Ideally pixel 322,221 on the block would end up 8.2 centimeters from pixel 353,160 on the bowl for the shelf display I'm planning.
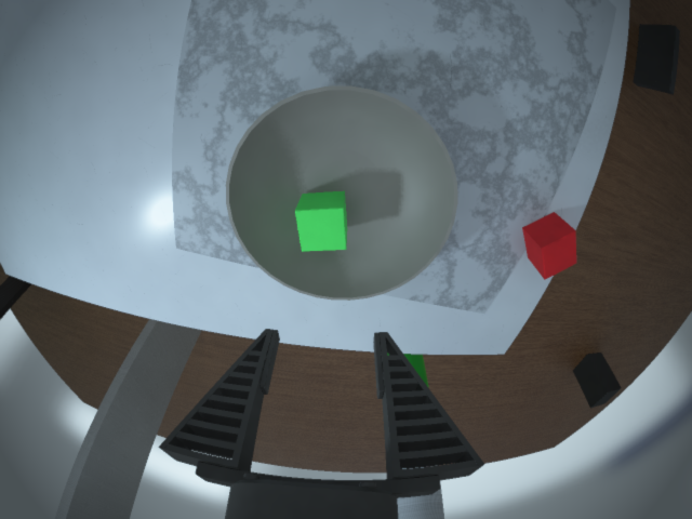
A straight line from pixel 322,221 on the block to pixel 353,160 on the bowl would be 6.1 centimeters long.
